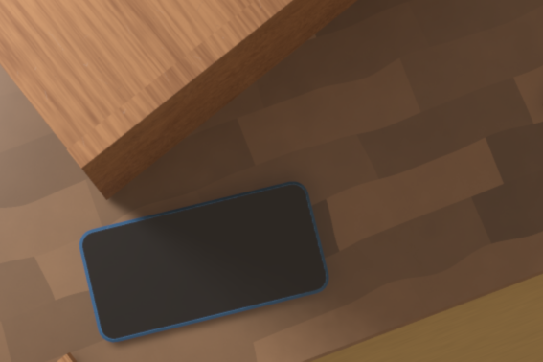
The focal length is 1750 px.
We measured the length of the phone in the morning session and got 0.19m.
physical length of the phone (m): 0.19
